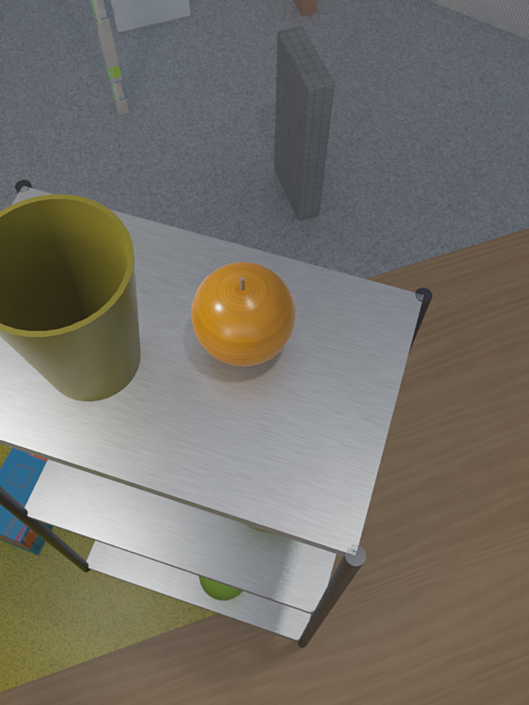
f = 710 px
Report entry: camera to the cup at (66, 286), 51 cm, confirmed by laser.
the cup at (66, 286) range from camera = 51 cm
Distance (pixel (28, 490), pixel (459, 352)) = 77 cm
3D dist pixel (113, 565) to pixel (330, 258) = 184 cm
